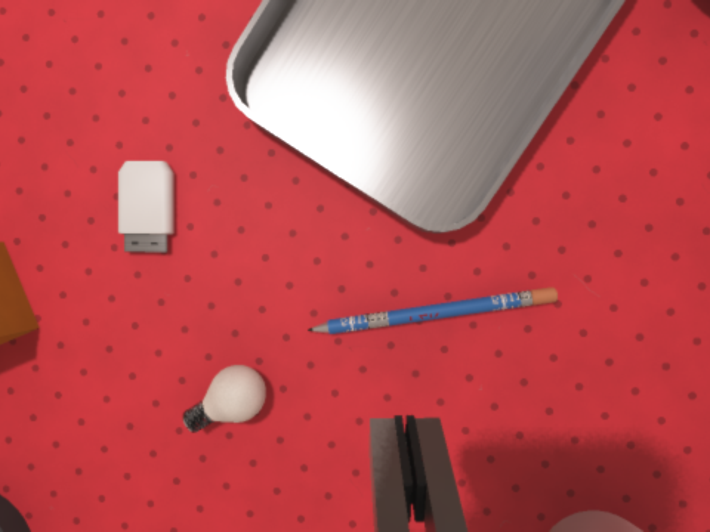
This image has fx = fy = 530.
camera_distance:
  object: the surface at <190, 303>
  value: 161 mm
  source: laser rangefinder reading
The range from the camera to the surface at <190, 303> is 161 mm.
